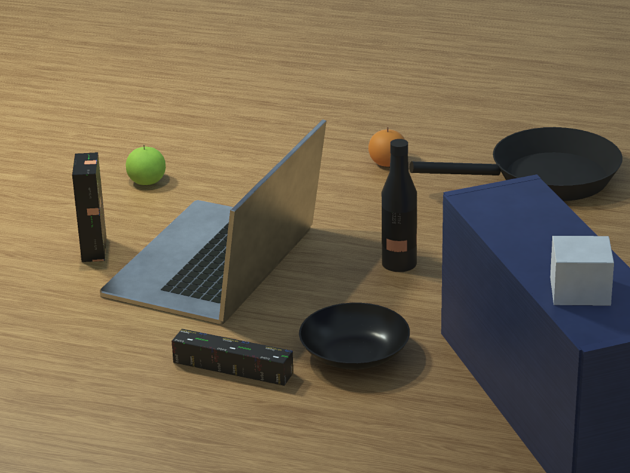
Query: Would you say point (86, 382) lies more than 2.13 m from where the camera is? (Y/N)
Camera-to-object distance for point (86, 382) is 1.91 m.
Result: N
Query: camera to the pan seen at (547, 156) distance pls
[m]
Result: ~2.36 m
